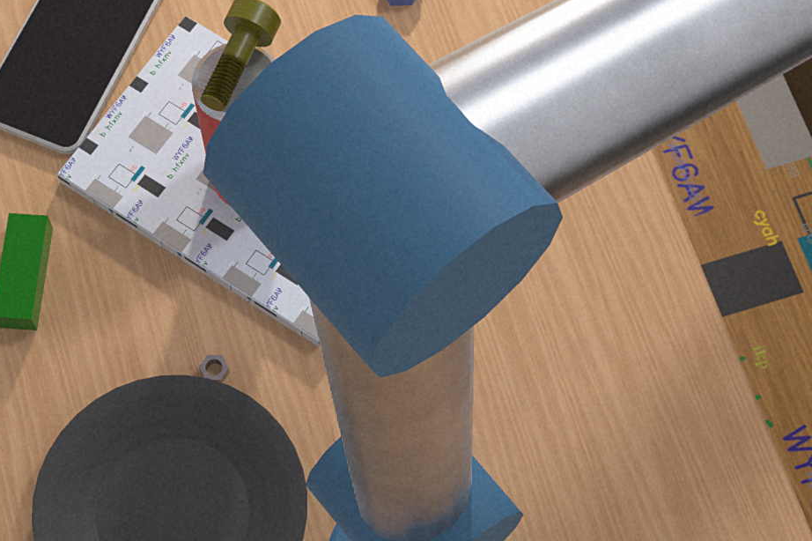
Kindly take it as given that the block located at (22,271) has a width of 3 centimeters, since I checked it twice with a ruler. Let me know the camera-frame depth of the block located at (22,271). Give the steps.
Physical size = 3.0 cm (given)
Opposite edges: (0, 267), (45, 274)
Apparent size = √((45 - 0)² + (274 - 267)²) = 46 px
Focal length ≈ 1860 px
Distance = focal length × physical size / apparent size = 1860 × 3.0 / 46 = 121.3 cm
